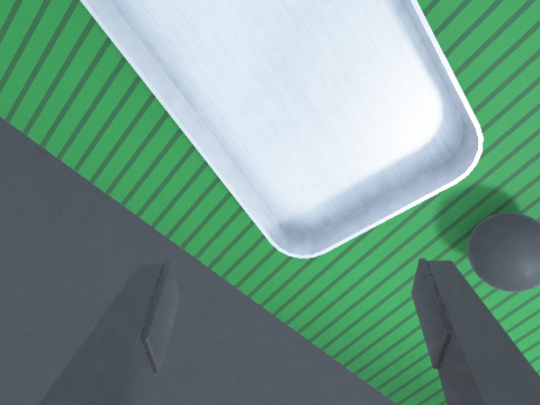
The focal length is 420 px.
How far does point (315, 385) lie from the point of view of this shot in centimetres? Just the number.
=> 132.1
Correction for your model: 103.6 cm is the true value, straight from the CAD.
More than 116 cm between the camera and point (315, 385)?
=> no
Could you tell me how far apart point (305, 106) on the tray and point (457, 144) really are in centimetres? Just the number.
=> 10.2
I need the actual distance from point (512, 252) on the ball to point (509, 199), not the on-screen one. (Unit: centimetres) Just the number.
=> 5.1
